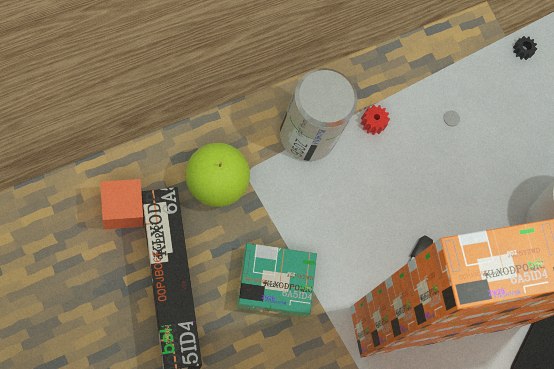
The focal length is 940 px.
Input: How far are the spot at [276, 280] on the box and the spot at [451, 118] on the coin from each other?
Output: ~12 inches
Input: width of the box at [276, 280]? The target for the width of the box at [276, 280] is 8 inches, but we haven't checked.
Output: ~3 inches
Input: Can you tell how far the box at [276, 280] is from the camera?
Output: ~40 inches
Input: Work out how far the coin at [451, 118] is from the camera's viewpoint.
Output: ~44 inches
